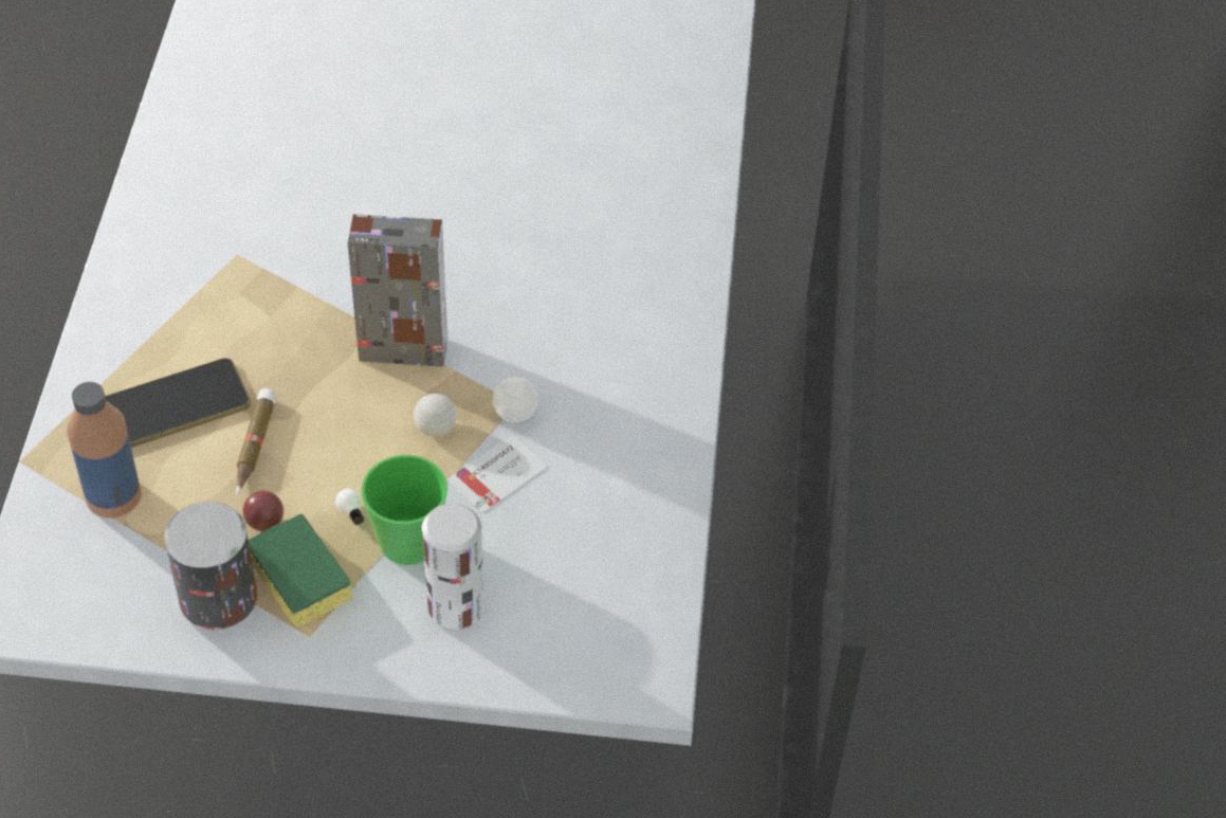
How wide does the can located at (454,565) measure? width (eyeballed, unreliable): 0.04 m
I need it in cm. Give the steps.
Depth ≈ 197.1 cm
Edge pixels: (425, 567), (482, 565)
Size in the image = √((482 - 425)² + (567 - 565)²) = 57 px
Focal length ≈ 2190 px
Actual size = depth × size in the image / focal length = 197.1 × 57 / 2190 = 5.1 cm
